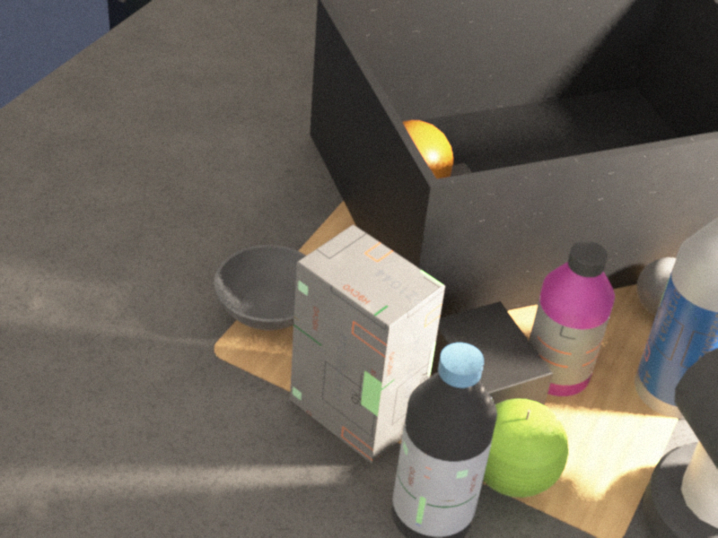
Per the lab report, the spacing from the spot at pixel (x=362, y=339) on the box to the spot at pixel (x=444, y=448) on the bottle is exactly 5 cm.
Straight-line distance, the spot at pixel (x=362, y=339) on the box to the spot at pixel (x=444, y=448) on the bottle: 5 cm.
